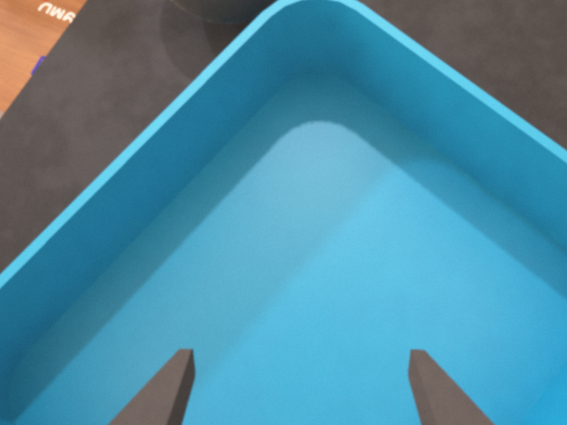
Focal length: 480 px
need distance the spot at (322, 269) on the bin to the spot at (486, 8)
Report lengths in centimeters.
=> 14.7 cm
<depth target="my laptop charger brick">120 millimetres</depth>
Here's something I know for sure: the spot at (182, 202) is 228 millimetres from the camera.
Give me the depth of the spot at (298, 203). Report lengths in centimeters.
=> 22.4 cm
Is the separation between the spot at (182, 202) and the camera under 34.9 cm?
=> yes
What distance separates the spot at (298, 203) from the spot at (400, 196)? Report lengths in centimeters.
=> 4.7 cm
